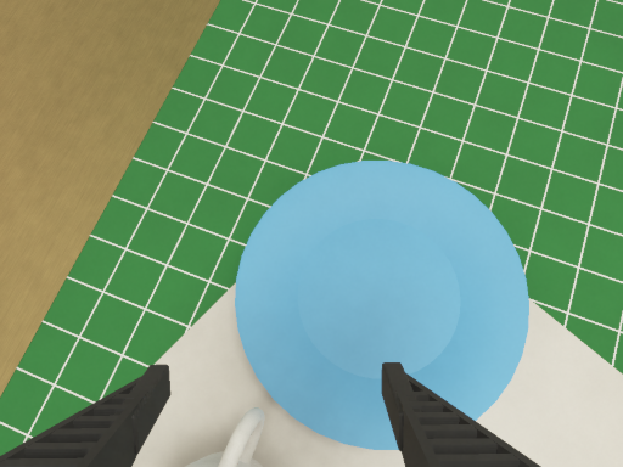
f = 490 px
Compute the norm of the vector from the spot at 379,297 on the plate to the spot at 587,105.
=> about 0.26 meters
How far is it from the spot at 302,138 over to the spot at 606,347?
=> about 0.29 meters
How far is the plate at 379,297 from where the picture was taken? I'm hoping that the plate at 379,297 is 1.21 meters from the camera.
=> about 0.38 meters
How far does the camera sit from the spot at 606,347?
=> about 0.37 meters
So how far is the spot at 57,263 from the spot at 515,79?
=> about 1.23 meters
